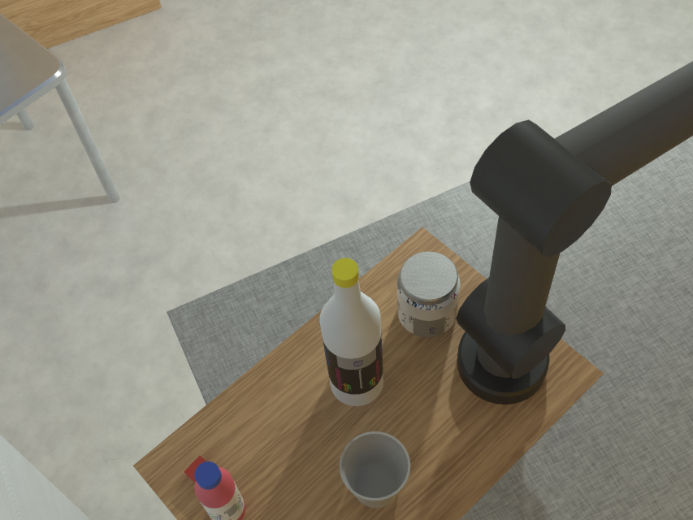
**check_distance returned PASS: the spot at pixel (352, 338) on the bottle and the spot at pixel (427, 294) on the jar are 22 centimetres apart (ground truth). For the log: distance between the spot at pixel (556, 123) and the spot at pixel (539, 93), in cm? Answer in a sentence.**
Between the spot at pixel (556, 123) and the spot at pixel (539, 93), the distance is 14.4 centimetres.

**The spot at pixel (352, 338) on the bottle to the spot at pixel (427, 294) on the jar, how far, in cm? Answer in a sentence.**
The 3D distance between the spot at pixel (352, 338) on the bottle and the spot at pixel (427, 294) on the jar comes to 22 centimetres.

